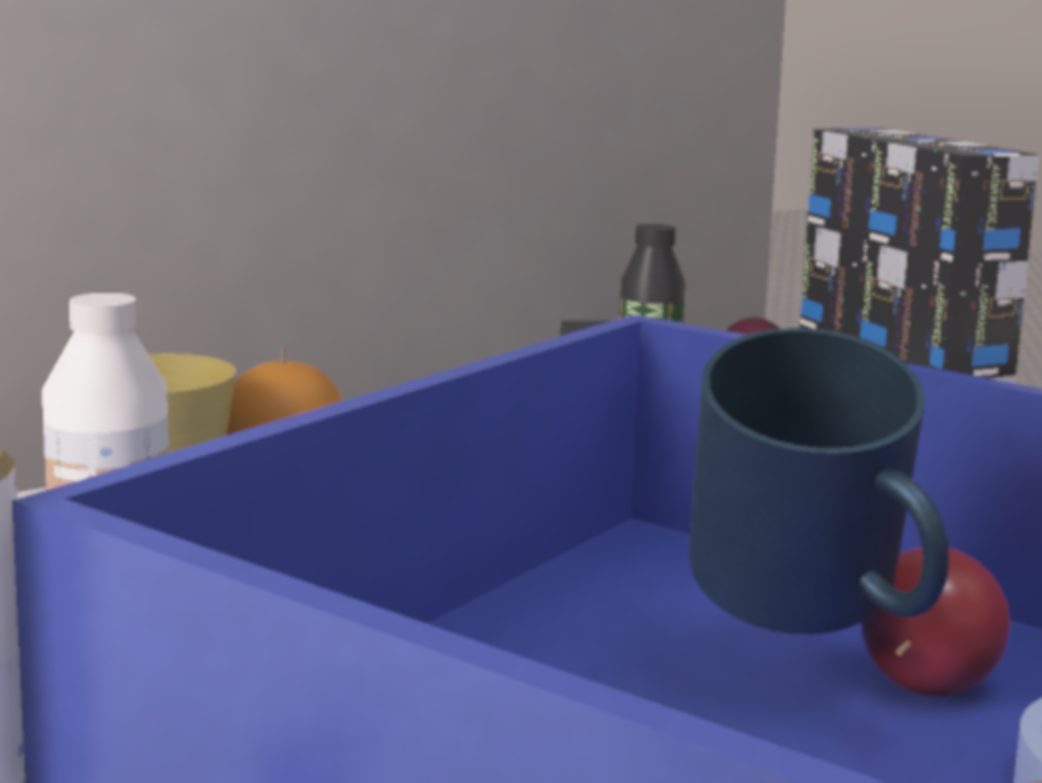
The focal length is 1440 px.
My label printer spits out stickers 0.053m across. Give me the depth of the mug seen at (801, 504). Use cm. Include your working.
Real size ≈ 9.0 cm
Edge pixels: (695, 481), (913, 481)
Size in the image = 913 − 695 = 218 px
Depth = focal length × real size / size in the image = 1440 × 9.0 / 218 = 59.4 cm
